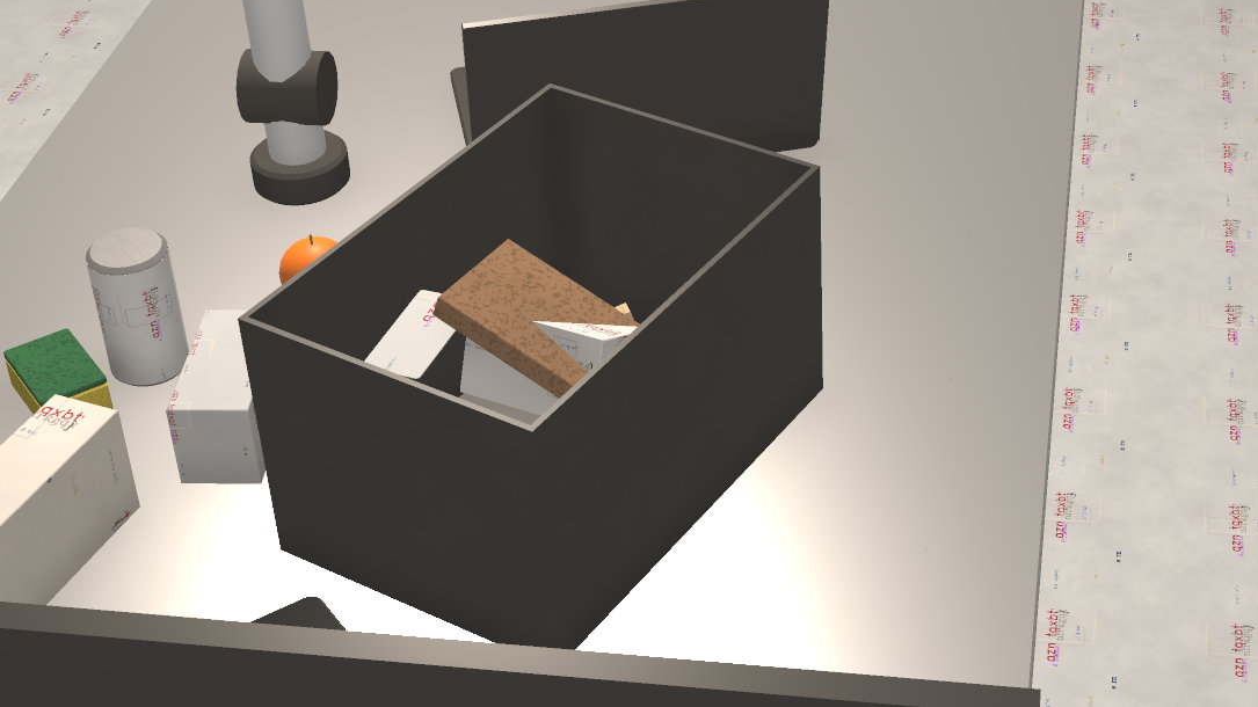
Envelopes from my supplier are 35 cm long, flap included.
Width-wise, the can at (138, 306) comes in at 6 cm.
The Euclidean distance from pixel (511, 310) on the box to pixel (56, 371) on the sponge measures 44 cm.
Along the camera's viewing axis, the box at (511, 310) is 177 cm out.
